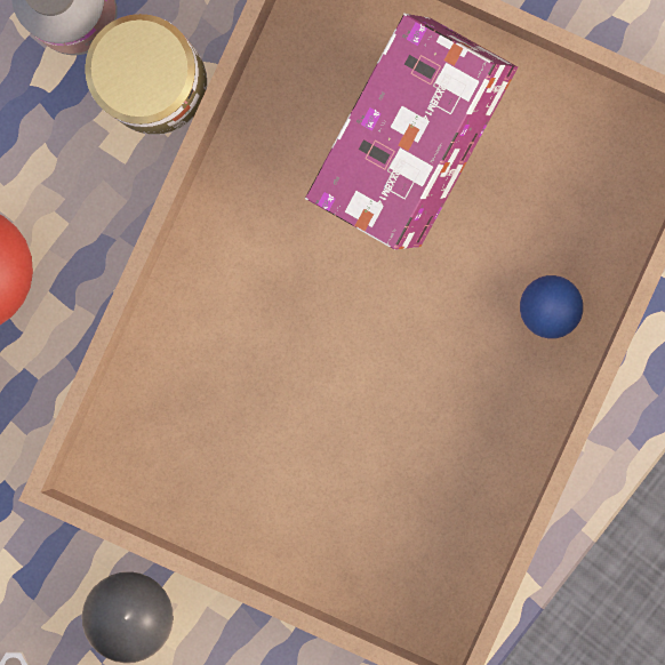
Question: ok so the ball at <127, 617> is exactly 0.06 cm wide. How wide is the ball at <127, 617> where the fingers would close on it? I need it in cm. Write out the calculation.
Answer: 0.06 cm can't be right, so I'll go by the picture.
Depth ≈ 239.5 cm
Opposite edges: (82, 617), (173, 617)
Apparent size = 173 - 82 = 91 px
Focal length ≈ 3880 px
Physical size = depth · apparent size / focal length = 239.5 · 91 / 3880 = 5.6 cm
